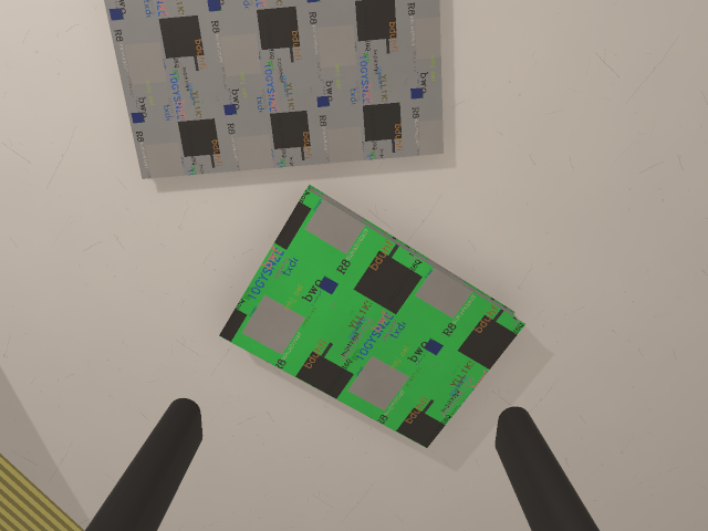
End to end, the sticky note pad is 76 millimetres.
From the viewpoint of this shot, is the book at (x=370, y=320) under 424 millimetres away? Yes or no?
Yes.
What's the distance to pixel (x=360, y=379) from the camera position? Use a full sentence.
Along the camera's viewing axis, pixel (x=360, y=379) is 381 millimetres out.
